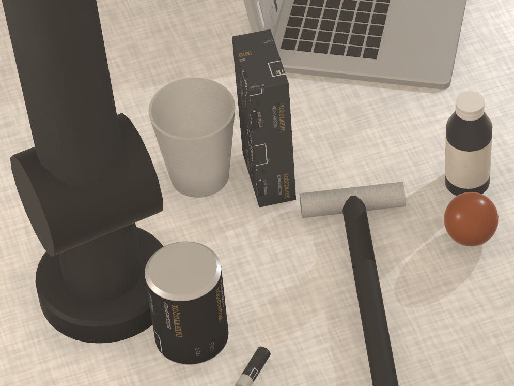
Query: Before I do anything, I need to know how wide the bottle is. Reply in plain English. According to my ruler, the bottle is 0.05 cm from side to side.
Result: That 0.05 cm doesn't fit this picture. I'd estimate 0.05 m.
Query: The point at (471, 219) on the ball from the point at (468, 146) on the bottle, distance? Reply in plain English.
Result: I'd say 0.08 m.
